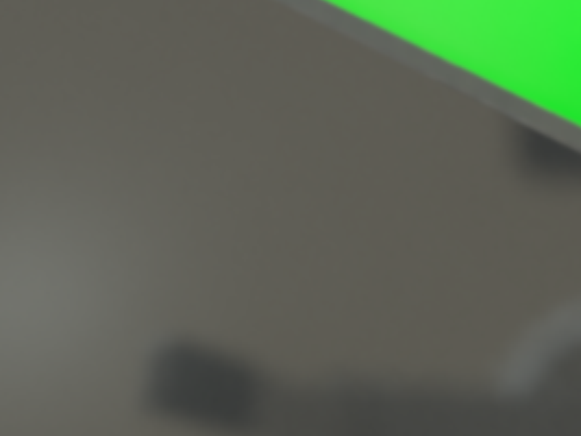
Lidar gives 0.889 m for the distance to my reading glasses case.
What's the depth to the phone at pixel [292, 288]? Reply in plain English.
That's 0.129 m.
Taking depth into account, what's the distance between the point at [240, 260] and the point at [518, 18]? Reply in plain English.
Approximately 0.038 m.
